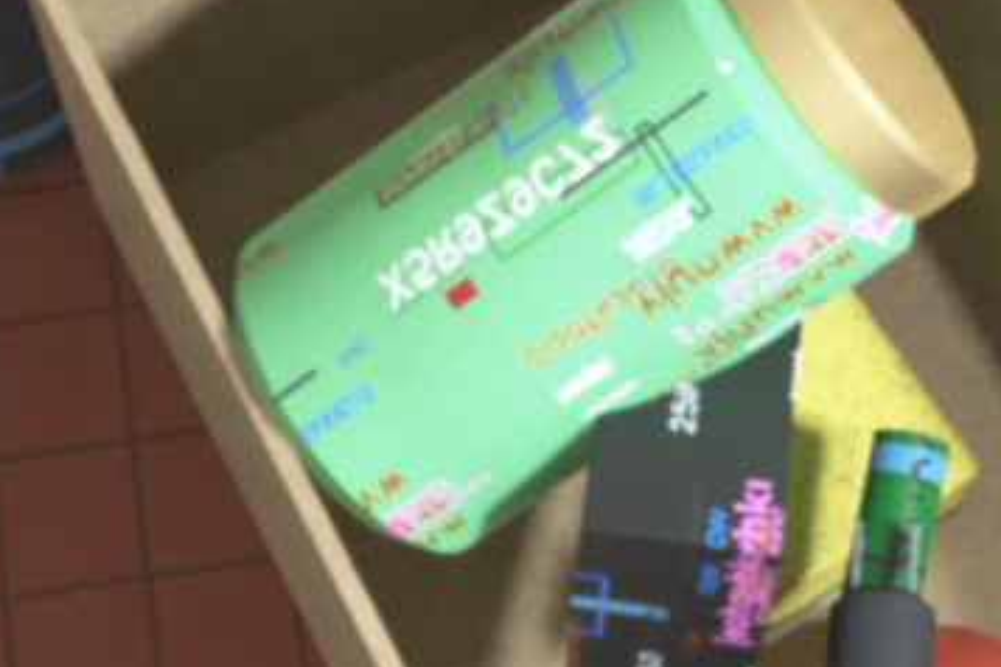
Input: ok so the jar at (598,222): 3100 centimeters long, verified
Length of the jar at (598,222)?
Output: It looks closer to 15.4 centimeters, so I'd double-check that 3100 centimeters.
